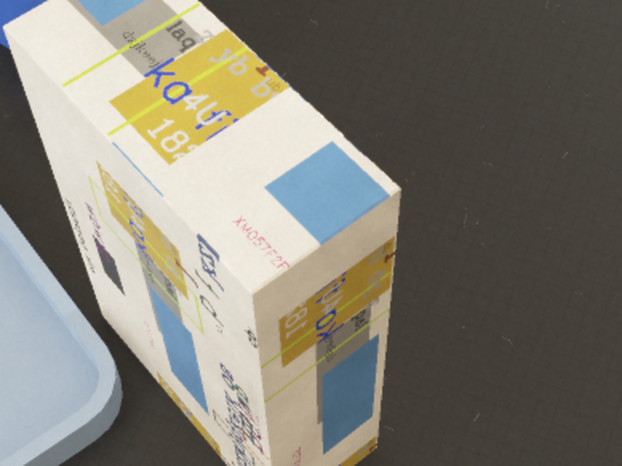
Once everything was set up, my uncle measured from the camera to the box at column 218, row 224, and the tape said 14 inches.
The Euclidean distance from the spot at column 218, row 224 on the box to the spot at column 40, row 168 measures 12 inches.
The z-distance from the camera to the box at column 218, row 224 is 14 inches.
